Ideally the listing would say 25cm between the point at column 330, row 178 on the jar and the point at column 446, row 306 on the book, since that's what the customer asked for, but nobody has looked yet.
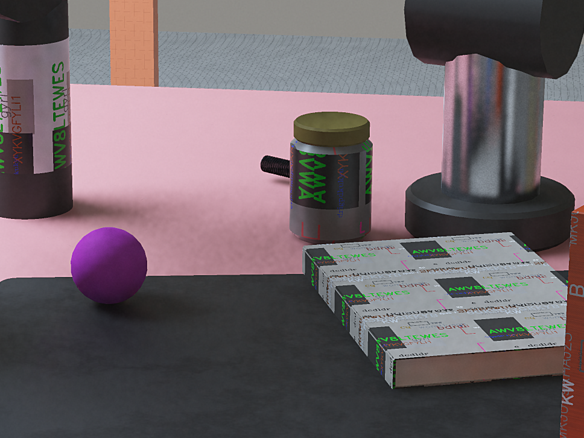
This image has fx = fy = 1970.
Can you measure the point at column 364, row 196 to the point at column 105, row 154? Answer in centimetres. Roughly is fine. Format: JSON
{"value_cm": 36}
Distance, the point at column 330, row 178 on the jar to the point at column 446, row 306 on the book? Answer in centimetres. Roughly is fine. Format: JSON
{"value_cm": 22}
